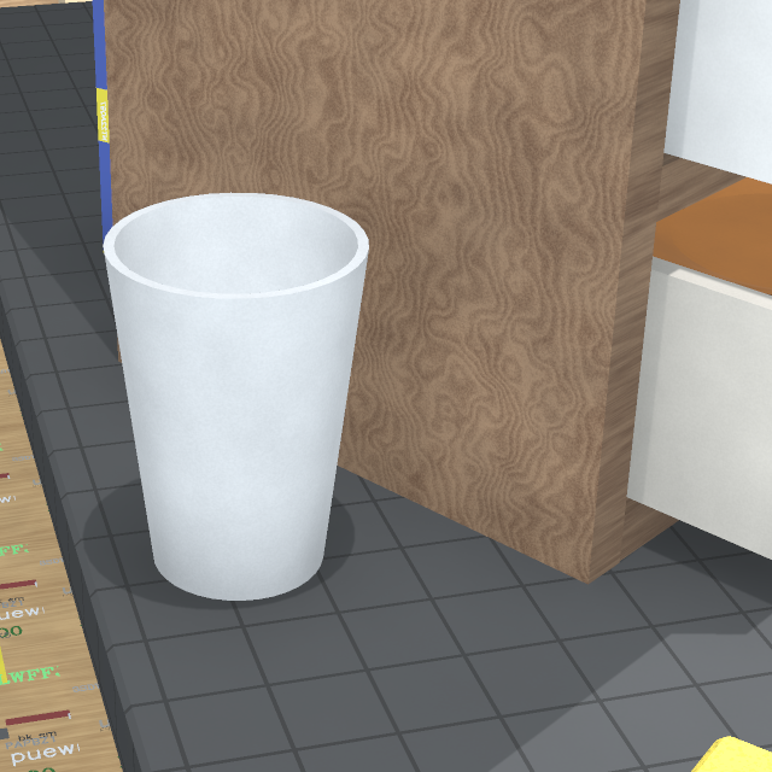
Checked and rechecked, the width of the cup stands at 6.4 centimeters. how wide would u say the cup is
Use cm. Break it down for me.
Real span = 6.4 cm, as given
No estimate is needed, so the answer is 6.4 cm.
